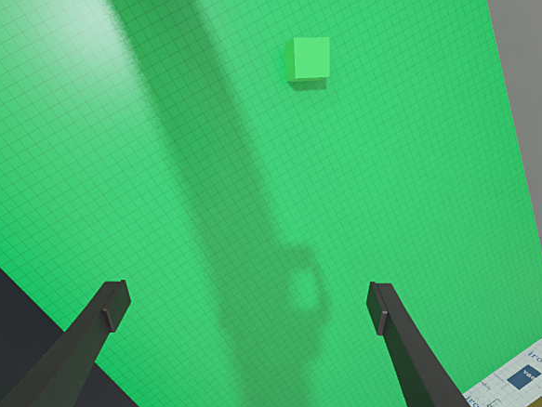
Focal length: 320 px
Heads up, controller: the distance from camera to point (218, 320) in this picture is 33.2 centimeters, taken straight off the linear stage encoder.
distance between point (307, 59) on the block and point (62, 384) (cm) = 26.7
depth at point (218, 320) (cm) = 33.2
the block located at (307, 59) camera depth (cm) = 26.7
